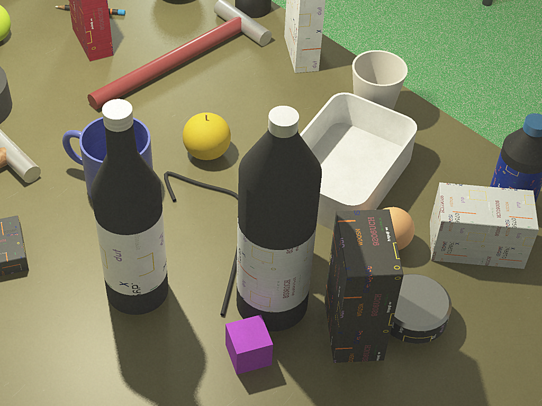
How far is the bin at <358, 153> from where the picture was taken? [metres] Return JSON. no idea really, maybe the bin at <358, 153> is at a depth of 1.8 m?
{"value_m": 1.34}
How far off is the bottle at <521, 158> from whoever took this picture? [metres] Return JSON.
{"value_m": 1.19}
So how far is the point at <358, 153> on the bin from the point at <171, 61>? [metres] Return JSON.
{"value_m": 0.32}
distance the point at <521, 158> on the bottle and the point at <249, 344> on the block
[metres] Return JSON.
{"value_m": 0.42}
